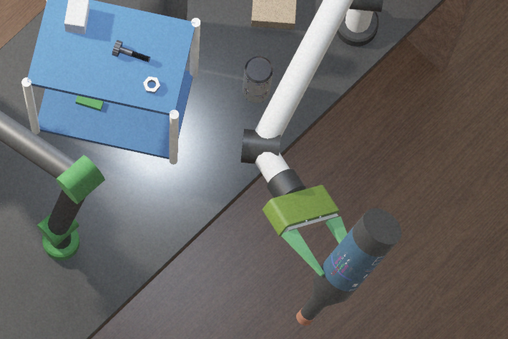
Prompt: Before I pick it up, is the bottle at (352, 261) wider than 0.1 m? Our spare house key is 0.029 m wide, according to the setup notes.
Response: Nope

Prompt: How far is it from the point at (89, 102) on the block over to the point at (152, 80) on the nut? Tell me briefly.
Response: They're about 0.31 m apart.

